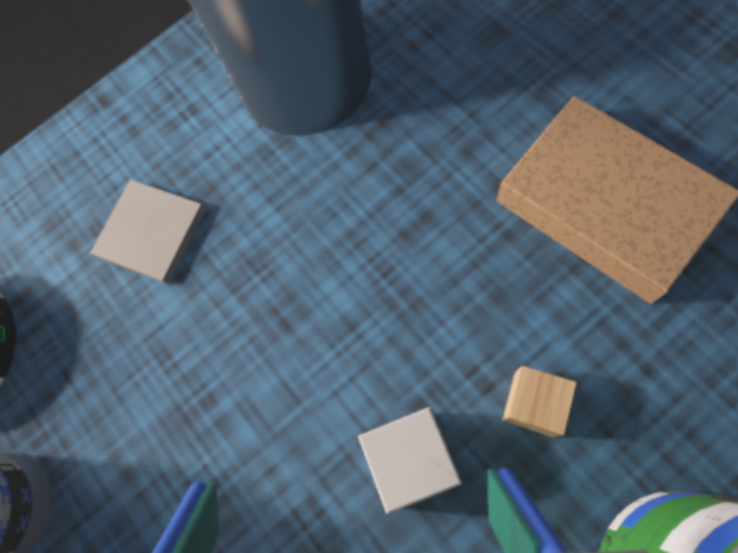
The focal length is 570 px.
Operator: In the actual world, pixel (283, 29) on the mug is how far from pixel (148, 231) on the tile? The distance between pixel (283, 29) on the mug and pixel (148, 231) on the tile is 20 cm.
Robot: 20 cm
